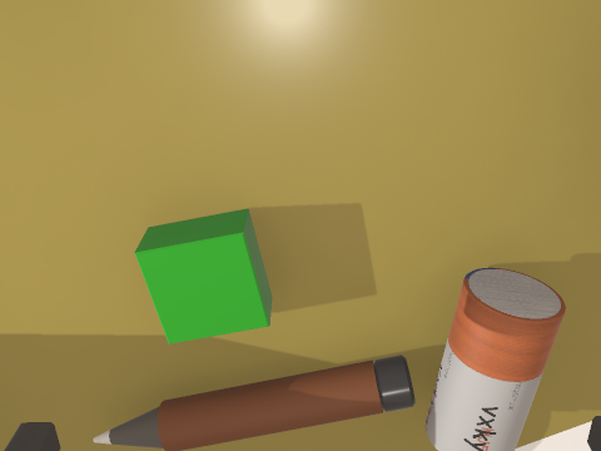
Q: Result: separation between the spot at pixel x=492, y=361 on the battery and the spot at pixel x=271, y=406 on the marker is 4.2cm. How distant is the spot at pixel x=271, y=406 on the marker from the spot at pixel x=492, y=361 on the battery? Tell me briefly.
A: Straight line: 4.2cm.
